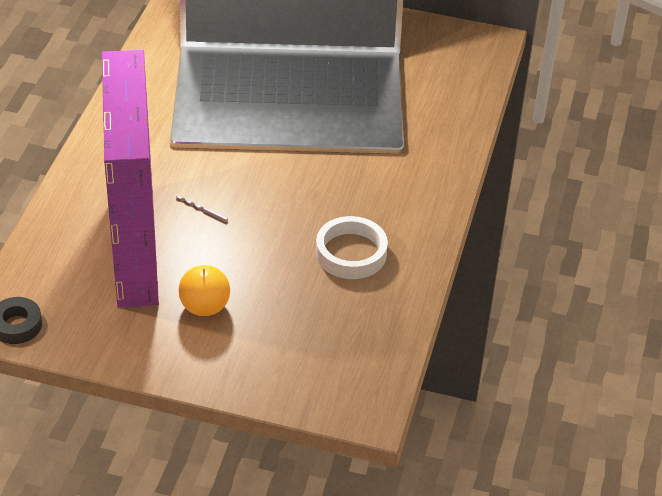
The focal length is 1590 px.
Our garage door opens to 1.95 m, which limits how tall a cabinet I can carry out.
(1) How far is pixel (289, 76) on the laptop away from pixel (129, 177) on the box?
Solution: 0.55 m
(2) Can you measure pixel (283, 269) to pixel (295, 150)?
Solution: 0.24 m
